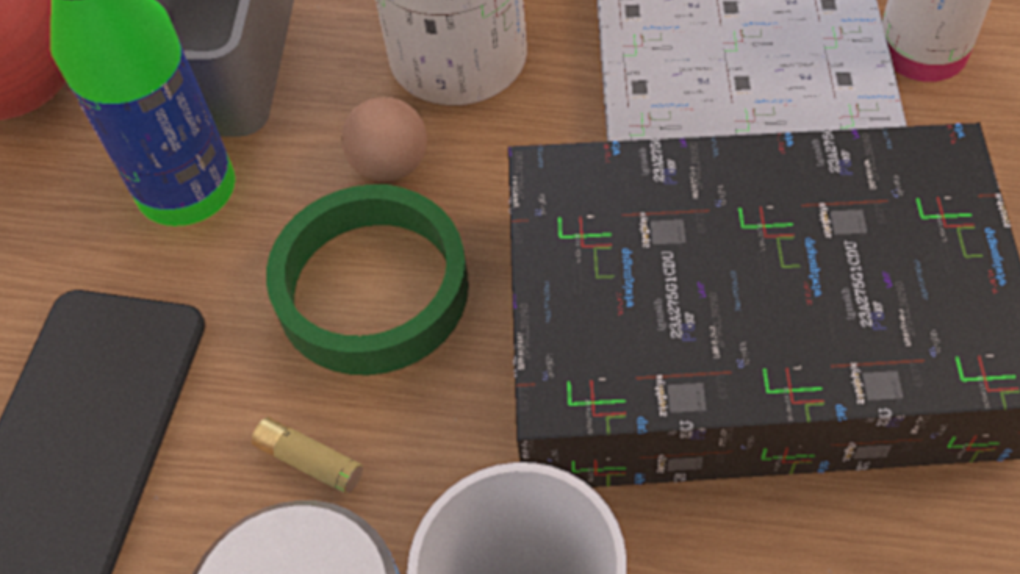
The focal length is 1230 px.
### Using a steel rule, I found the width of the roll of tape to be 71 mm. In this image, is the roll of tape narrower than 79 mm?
Yes.

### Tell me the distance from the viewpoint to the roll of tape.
Approximately 472 mm.

